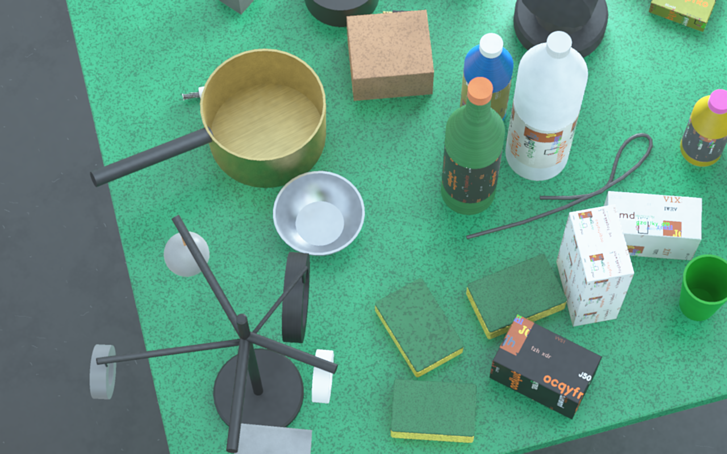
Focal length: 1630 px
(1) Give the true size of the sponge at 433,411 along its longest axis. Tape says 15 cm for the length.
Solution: 15 cm
